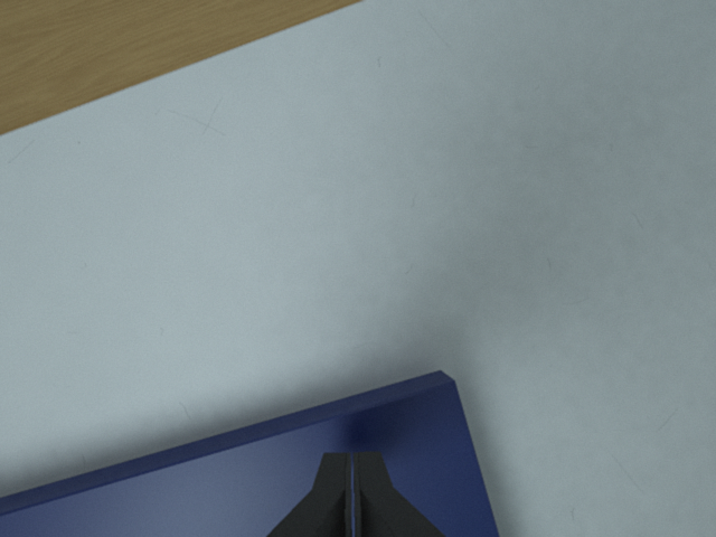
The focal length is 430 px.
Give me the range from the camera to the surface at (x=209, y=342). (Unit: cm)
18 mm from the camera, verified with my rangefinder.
18 mm can't be right. It looks like about 18.5 cm.

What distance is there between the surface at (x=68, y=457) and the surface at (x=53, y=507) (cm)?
approximately 2.9 cm

